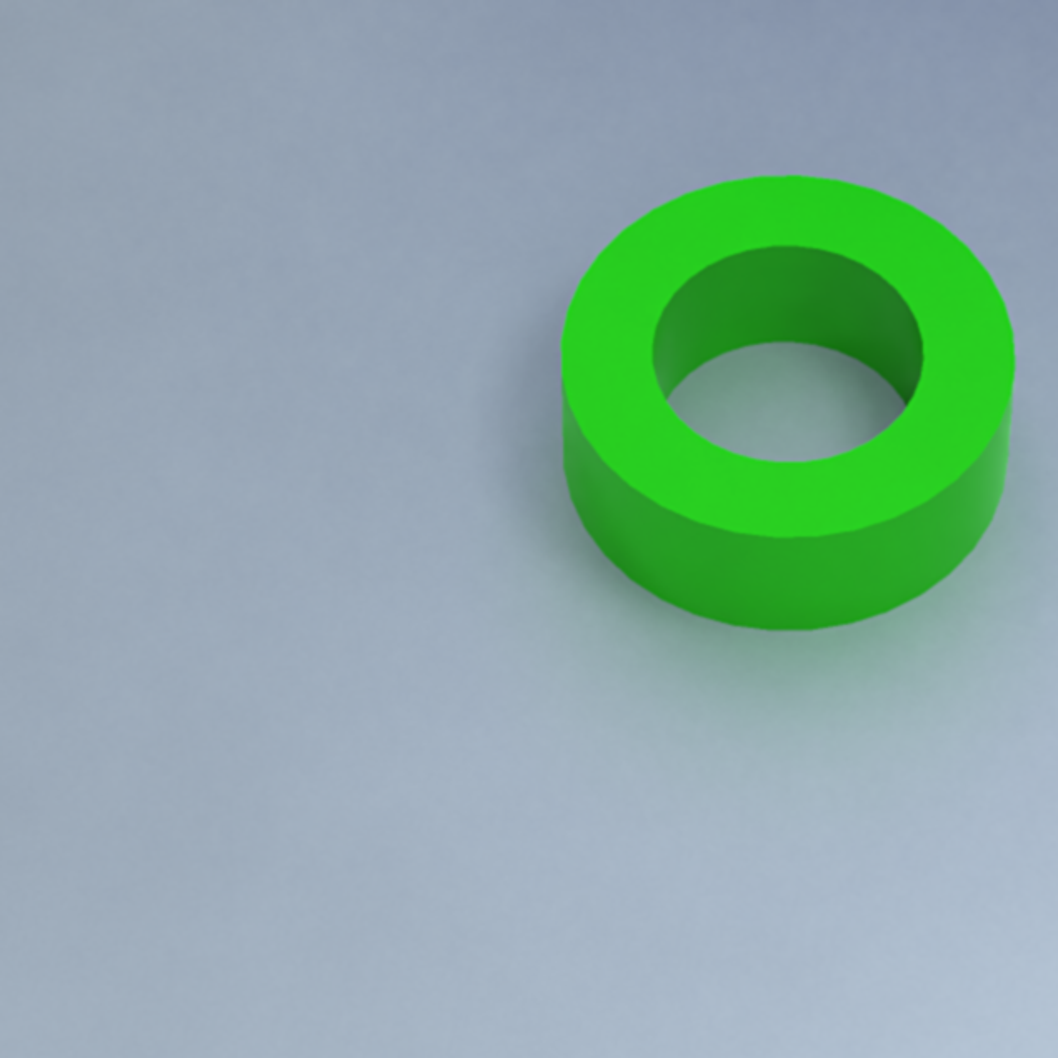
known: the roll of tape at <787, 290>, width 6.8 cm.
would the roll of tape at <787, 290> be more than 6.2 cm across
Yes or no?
yes
